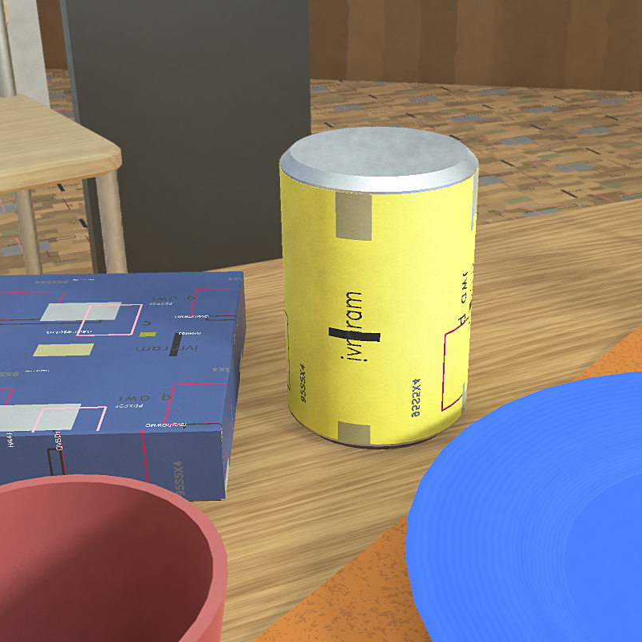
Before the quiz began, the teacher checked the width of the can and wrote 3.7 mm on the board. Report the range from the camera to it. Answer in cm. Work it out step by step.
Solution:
3.7 mm can't be right, so I'll go by the picture.
True span ≈ 7.1 cm
Edge pixels: (284, 288), (472, 288)
Apparent span = 472 - 284 = 188 px
Focal length ≈ 1010 px
Depth = focal length * true span / apparent span = 1010 * 7.1 / 188 = 38.1 cm
